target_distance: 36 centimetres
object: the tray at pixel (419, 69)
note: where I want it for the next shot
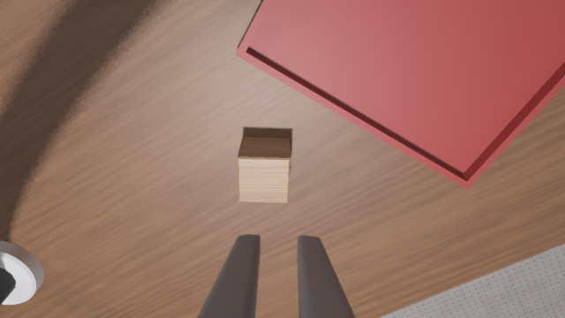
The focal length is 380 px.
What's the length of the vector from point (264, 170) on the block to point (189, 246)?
17.3 centimetres.
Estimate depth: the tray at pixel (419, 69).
37.3 centimetres.
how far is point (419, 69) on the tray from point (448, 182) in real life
14 centimetres.
